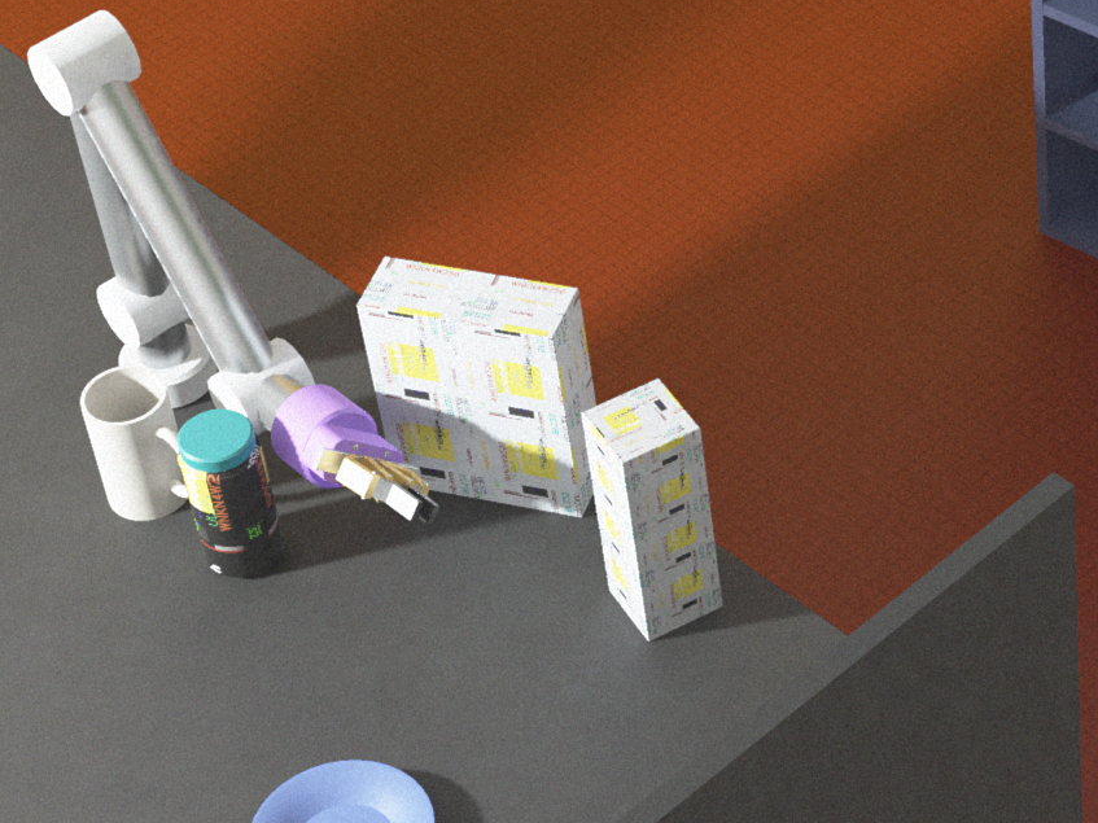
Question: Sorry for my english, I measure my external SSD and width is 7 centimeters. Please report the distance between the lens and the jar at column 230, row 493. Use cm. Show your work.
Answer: Real size ~ 6.3 cm
Edge pixels: (191, 502), (268, 483)
Size in pixels = sqrt((268 - 191)**2 + (502 - 483)**2) = 79 px
Focal length ~ 3530 px
Depth = focal length * real size / size in pixels = 3530 * 6.3 / 79 = 281.5 cm
